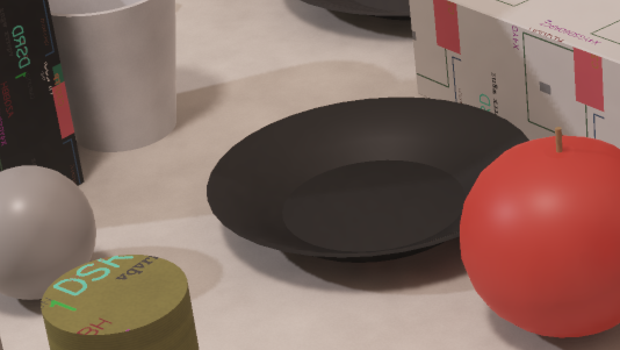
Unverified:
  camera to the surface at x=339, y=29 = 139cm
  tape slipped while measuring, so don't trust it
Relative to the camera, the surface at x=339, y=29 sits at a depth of 104cm.
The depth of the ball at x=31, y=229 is 77cm.
